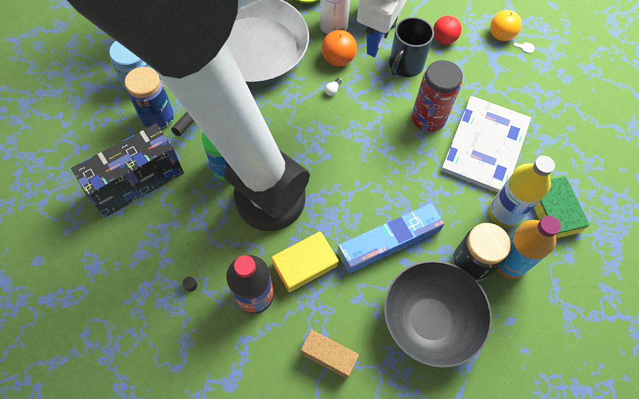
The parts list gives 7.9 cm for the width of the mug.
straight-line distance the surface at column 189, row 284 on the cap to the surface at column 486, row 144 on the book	66.2 cm.
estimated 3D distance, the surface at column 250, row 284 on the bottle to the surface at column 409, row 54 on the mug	61.4 cm.
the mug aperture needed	7.9 cm.
